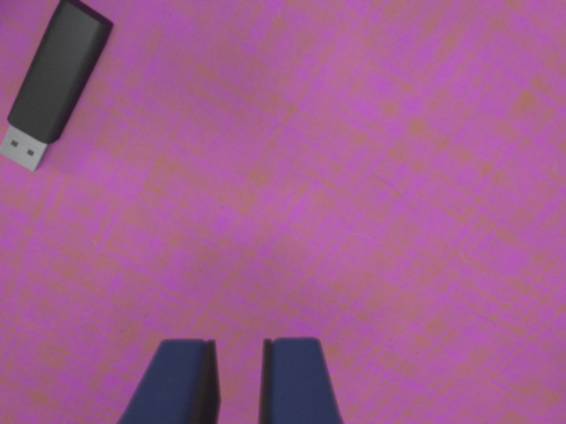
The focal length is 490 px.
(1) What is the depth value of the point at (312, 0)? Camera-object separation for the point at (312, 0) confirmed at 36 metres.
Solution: It looks closer to 0.14 metres, so I'd double-check that 36 metres.
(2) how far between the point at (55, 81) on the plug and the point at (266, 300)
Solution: 0.1 metres
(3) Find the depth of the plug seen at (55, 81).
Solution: 0.14 metres
